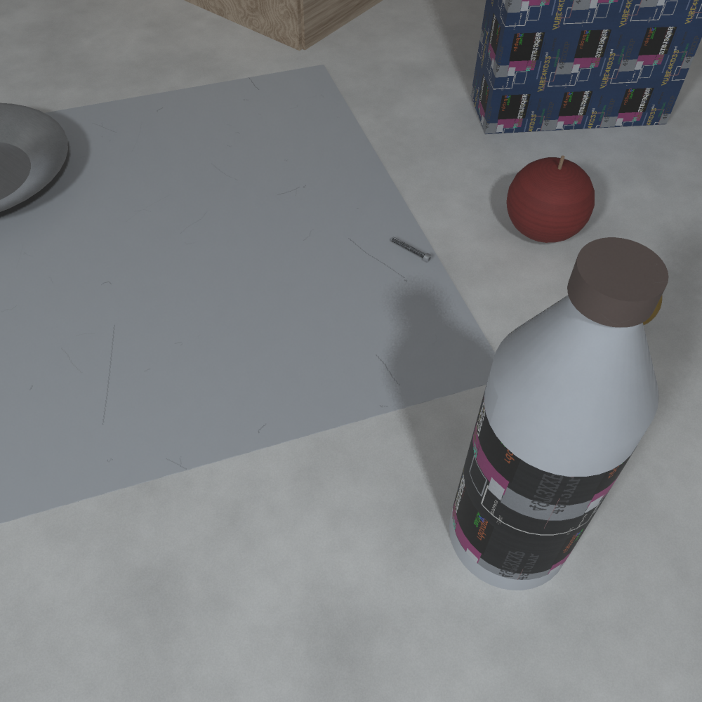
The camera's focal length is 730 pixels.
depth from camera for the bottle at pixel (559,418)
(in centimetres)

About 27 cm.

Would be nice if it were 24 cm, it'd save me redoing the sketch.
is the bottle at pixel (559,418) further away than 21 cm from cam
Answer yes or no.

yes

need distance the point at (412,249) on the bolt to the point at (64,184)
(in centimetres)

It's about 28 cm.

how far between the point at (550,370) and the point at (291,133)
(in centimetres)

Somewhere around 43 cm.

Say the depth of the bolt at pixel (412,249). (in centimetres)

About 54 cm from the camera.

